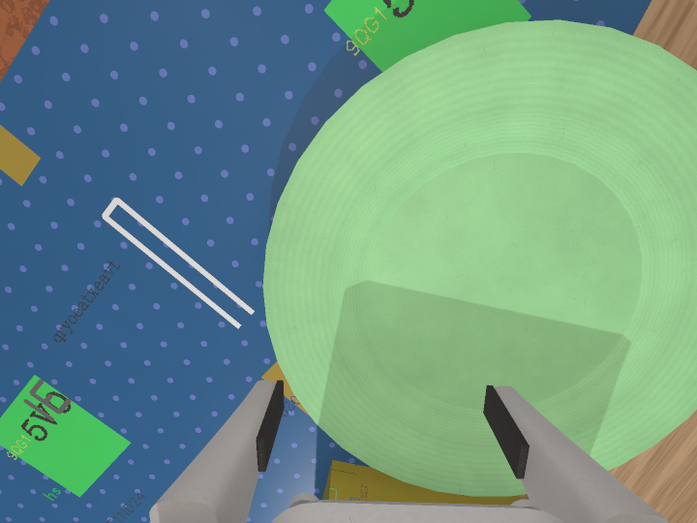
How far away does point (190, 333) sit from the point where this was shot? Roughly 22.5 centimeters
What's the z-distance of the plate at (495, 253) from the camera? Roughly 20.2 centimeters
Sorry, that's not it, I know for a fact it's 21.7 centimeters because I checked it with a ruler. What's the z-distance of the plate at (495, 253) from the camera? 21.7 centimeters
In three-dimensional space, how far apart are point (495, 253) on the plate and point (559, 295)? Roughly 4.9 centimeters
